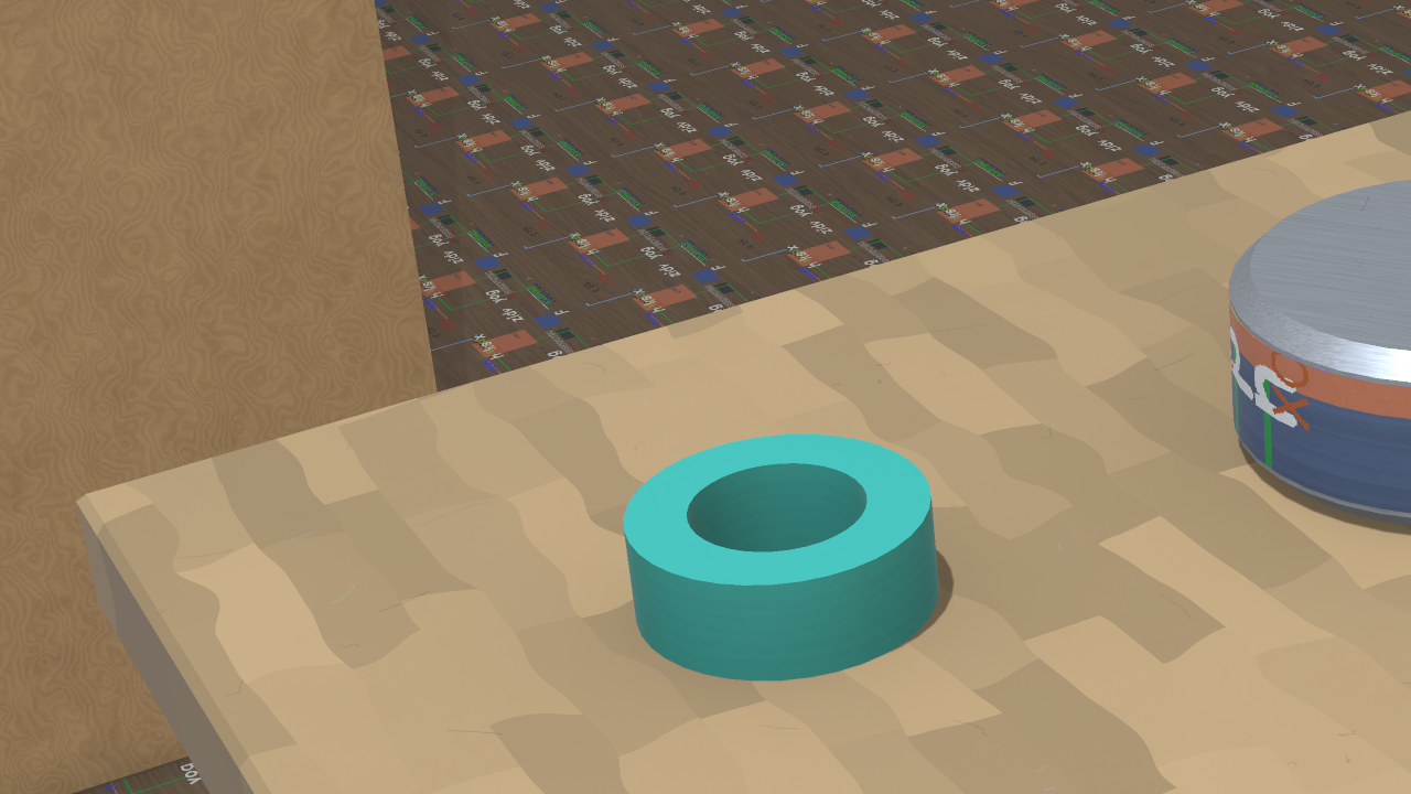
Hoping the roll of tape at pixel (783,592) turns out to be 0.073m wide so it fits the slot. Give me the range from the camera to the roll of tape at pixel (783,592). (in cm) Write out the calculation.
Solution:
True size ≈ 5.3 cm
Edges: (630, 574), (934, 540)
Apparent size = sqrt((934 - 630)^2 + (574 - 540)^2) = 306 px
Focal length ≈ 3190 px
Depth = focal length * true size / apparent size = 3190 * 5.3 / 306 = 55.3 cm
